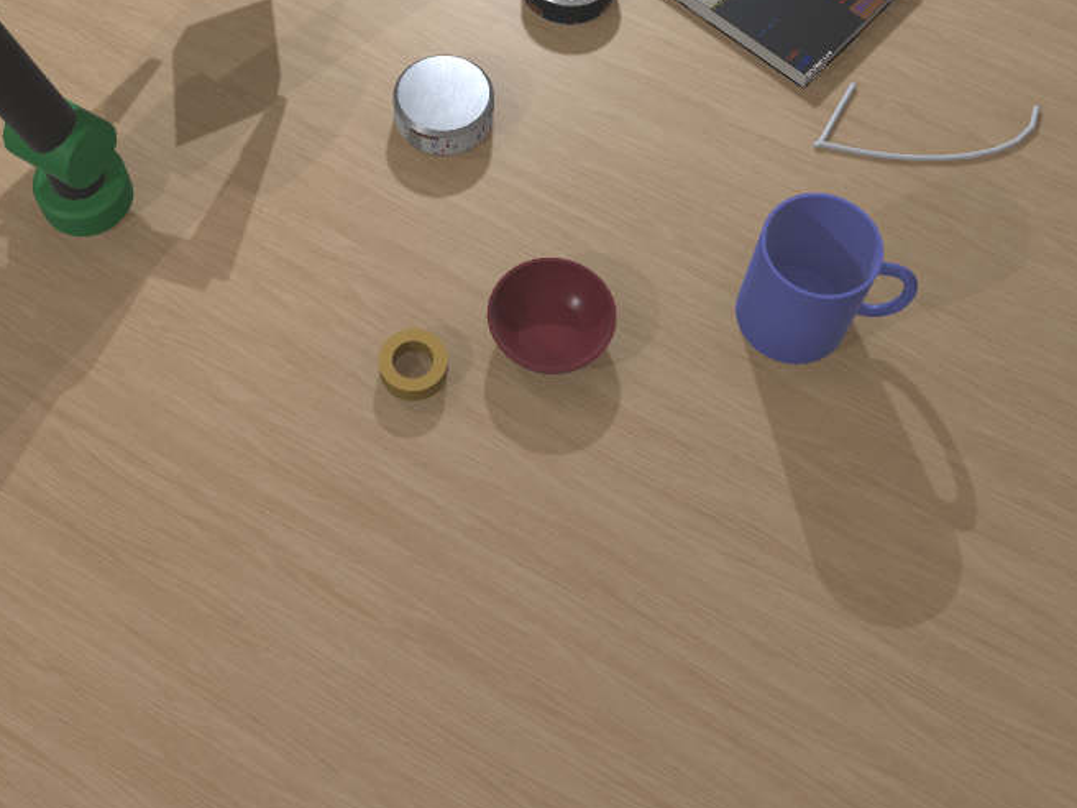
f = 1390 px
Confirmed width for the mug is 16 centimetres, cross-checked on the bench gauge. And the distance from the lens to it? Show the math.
Real span = 16.0 cm (given)
Endpoints: (738, 320), (879, 232)
Apparent span = √((879 - 738)² + (320 - 232)²) = 166 px
Distance = focal length × real span / apparent span = 1390 × 16.0 / 166 = 134.0 cm
